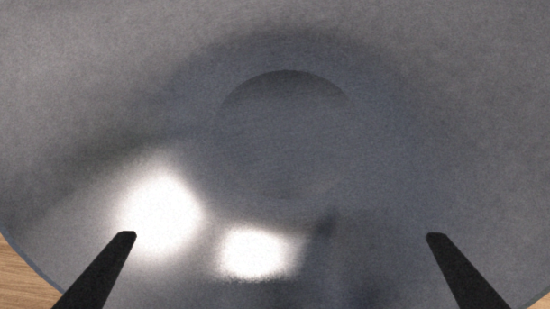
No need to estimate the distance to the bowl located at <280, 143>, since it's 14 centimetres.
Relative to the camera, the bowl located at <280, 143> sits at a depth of 14 centimetres.
